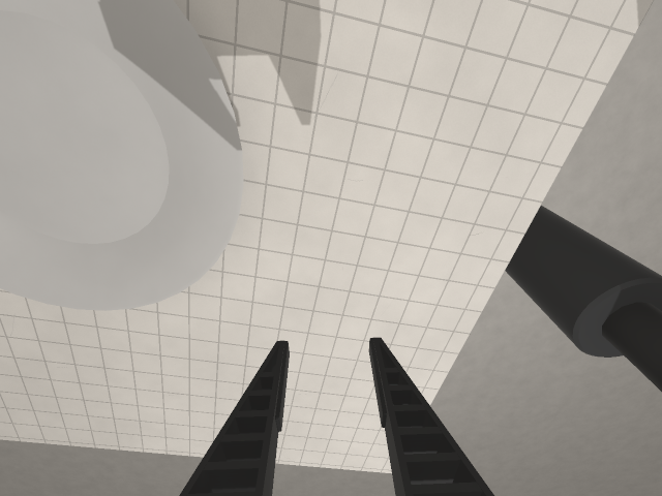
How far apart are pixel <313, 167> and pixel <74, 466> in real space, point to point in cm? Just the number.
226.1
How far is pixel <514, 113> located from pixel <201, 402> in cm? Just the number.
38.8
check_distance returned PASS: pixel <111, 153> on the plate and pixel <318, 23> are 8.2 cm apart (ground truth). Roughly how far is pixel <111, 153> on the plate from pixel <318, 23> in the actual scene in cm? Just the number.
8.2
